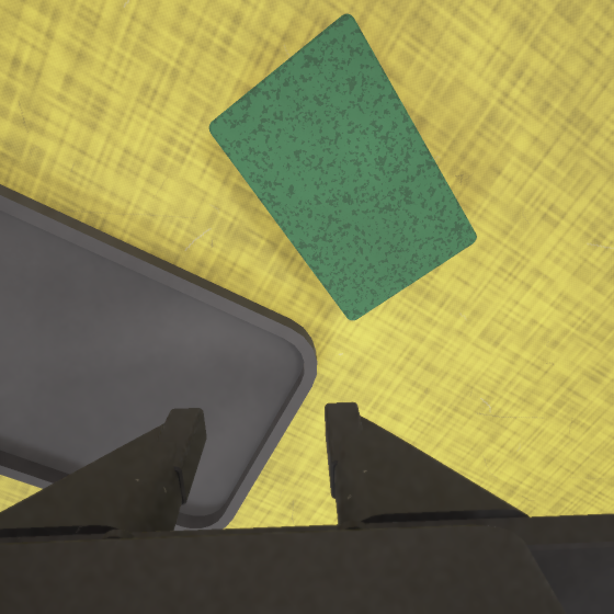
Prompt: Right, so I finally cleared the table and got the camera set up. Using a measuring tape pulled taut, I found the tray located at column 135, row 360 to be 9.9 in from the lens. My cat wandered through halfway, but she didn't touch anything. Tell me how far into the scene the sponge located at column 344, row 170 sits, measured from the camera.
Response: approx. 7.6 in

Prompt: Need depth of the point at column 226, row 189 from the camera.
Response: approx. 8.7 in

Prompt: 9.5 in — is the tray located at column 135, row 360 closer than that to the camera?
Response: no

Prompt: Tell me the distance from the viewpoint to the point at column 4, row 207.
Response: approx. 8.2 in

